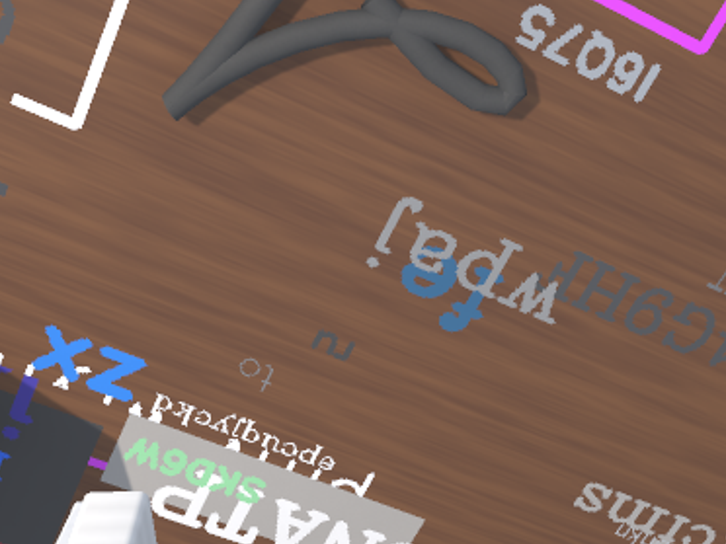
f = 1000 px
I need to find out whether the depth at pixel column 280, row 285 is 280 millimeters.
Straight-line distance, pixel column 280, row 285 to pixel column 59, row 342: 61 millimeters.
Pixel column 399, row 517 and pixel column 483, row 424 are 40 millimeters apart.
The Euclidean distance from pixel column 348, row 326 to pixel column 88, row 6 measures 102 millimeters.
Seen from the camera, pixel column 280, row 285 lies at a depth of 262 millimeters.
